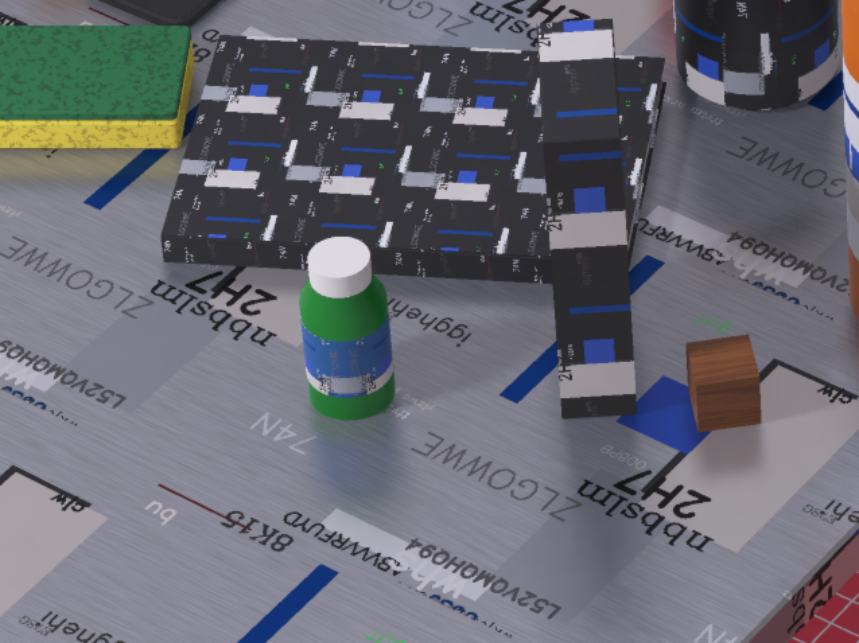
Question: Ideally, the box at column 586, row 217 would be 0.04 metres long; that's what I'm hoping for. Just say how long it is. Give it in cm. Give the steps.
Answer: Depth: about 287.0 cm
Edges: (574, 22), (599, 416)
Size in the image = sqrt((599 - 574)^2 + (416 - 22)^2) = 395 px
Focal length: about 5980 px
Actual size = depth * size in the image / focal length = 287.0 * 395 / 5980 = 19.0 cm
